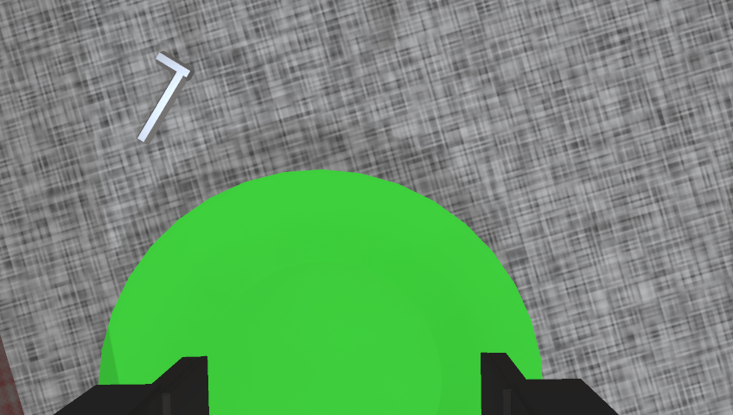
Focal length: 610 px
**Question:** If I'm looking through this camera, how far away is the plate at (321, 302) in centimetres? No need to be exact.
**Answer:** 27

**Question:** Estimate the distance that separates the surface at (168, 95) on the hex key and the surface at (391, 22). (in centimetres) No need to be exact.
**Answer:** 10

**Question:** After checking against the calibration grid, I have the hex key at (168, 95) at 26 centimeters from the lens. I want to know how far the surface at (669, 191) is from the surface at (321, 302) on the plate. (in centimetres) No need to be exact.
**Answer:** 16

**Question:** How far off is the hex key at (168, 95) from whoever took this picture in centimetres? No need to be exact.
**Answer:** 26

